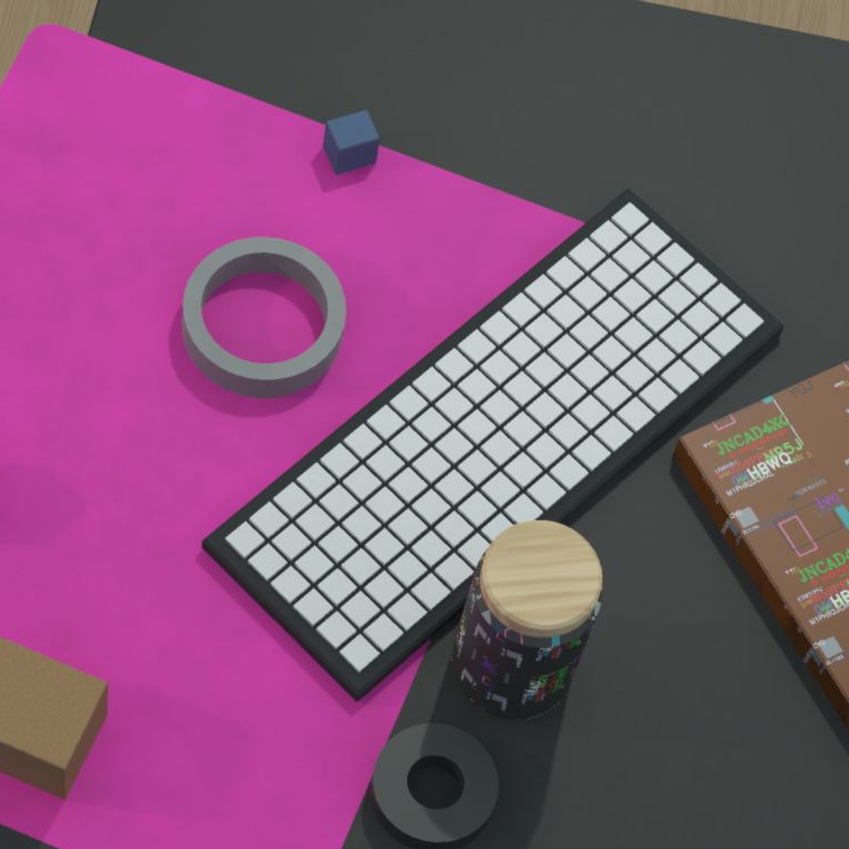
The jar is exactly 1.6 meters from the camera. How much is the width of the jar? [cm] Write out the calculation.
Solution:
Distance ≈ 160.0 cm (your figure)
Edge pixels: (466, 599), (587, 639)
Size in pixels = √((587 - 466)² + (639 - 599)²) = 127 px
Focal length ≈ 3020 px
Actual size = distance · size in pixels / focal length = 160.0 · 127 / 3020 = 6.7 cm
